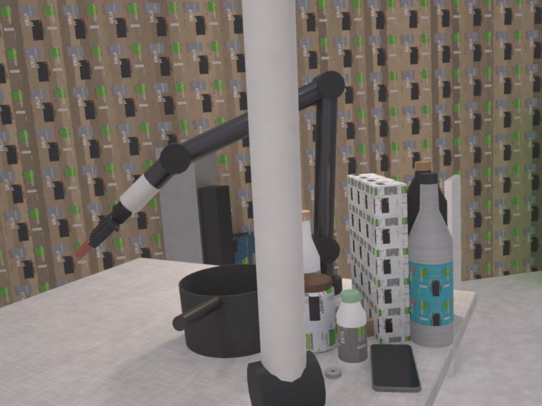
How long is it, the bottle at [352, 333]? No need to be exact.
13 cm
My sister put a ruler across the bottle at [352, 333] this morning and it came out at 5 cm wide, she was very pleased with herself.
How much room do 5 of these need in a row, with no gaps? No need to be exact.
25 cm
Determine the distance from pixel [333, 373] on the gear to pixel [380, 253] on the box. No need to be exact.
24 cm
